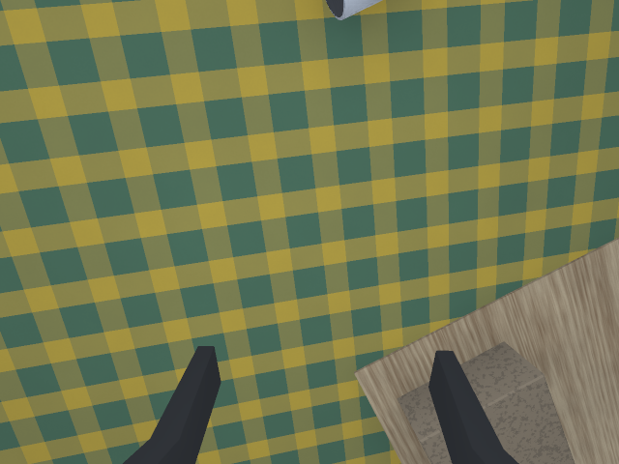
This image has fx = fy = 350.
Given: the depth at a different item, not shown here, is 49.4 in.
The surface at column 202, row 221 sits 6.8 in from the camera.
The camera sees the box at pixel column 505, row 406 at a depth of 7.3 in.
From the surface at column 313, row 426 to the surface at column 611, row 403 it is 8.3 in.
